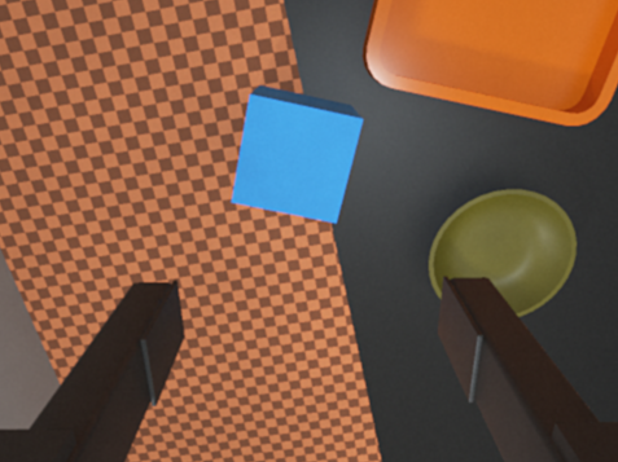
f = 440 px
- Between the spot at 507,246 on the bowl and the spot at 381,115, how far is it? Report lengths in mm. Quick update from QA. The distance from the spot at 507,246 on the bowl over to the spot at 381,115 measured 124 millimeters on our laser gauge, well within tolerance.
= 124
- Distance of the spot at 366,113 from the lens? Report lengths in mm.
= 268
